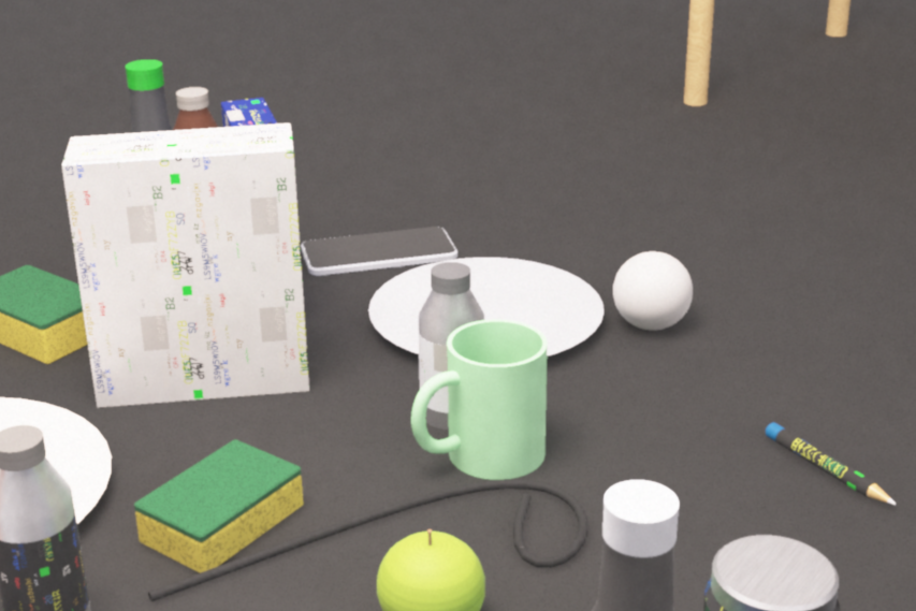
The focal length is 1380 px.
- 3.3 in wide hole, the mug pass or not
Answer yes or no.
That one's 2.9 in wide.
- yes
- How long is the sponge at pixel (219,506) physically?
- 3.4 in
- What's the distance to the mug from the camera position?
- 29.9 in
